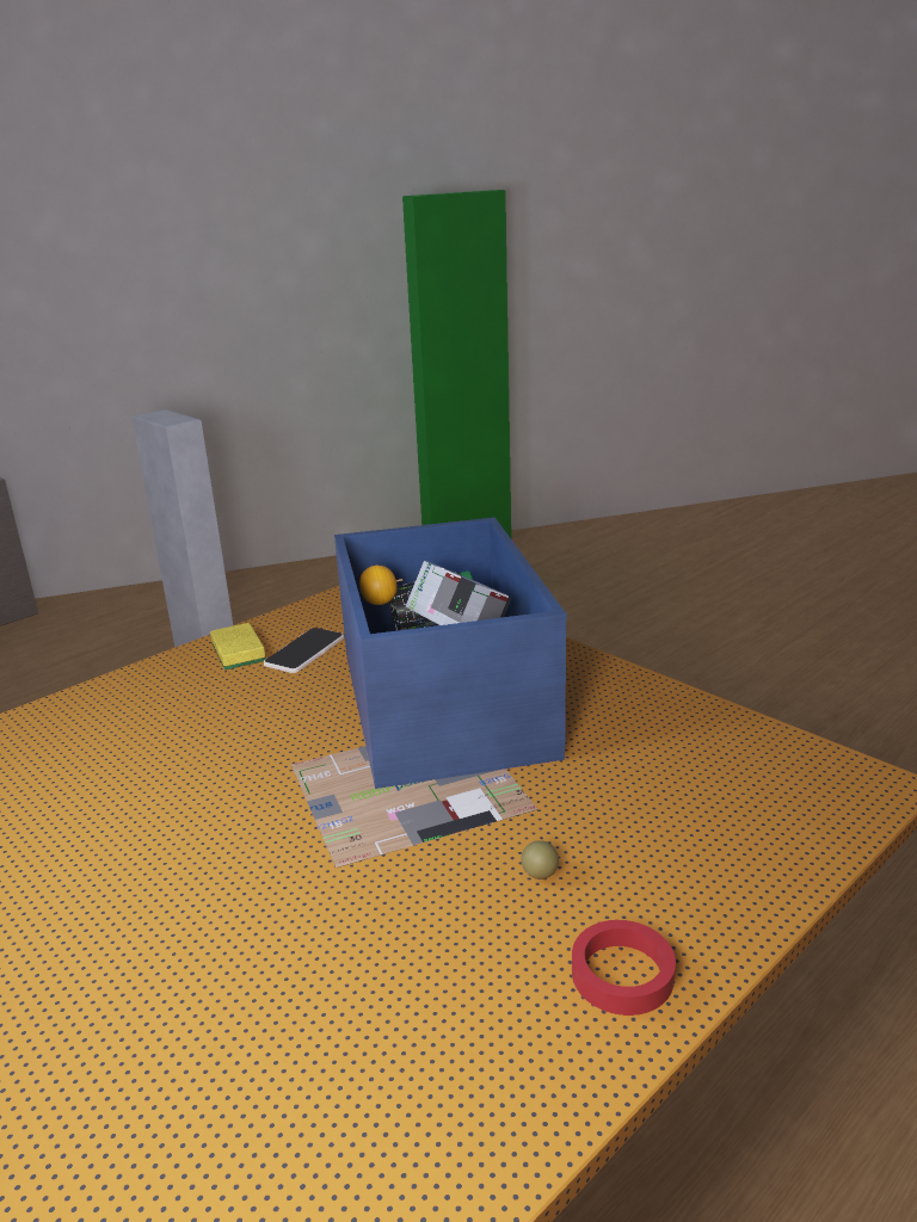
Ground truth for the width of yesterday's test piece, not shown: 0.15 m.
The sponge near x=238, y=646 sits 1.58 m from the camera.
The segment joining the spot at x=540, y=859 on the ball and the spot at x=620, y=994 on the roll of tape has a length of 0.19 m.
